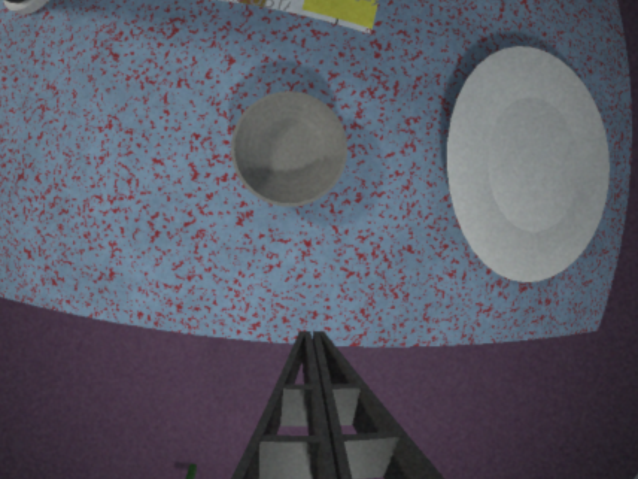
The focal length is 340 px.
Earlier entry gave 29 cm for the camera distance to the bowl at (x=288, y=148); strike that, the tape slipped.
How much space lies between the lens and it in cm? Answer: Approximately 28.8 cm.
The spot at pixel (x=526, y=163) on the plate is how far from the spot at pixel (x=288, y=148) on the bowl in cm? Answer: It comes to 25.3 cm.
